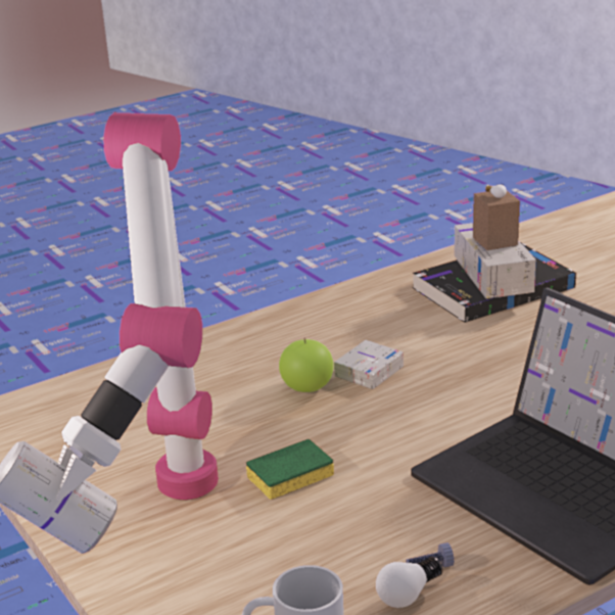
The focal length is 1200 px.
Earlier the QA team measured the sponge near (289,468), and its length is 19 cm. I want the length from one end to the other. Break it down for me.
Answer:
Physical size: about 19.0 cm (as stated)
Answer: 19.0 cm
